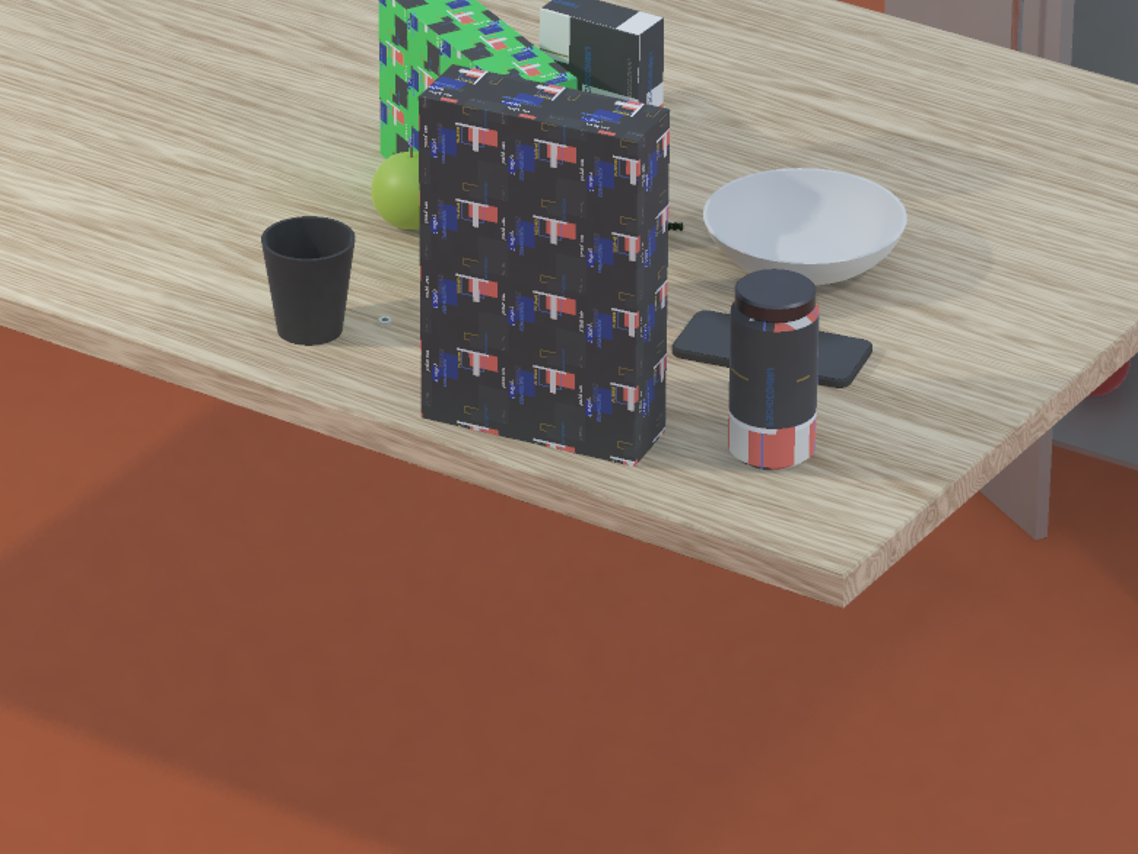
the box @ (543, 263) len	0.29 m
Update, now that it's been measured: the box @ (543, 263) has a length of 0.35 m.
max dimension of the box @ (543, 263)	0.35 m
